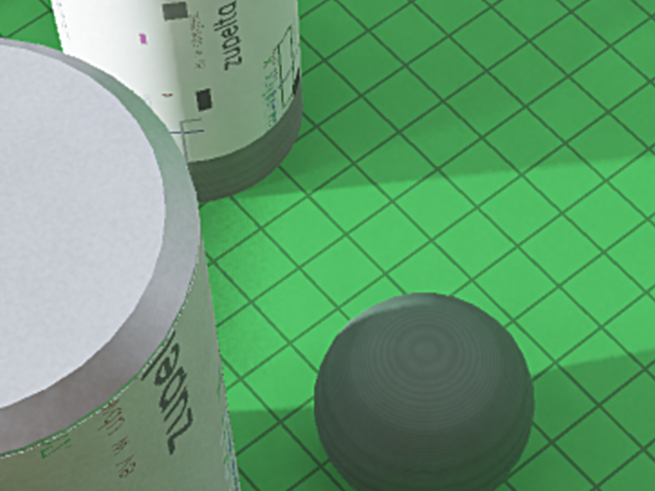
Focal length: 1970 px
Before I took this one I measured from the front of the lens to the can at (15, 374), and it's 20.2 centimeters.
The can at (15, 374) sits 20.2 centimeters from the camera.
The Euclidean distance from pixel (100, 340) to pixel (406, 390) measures 8.3 centimeters.
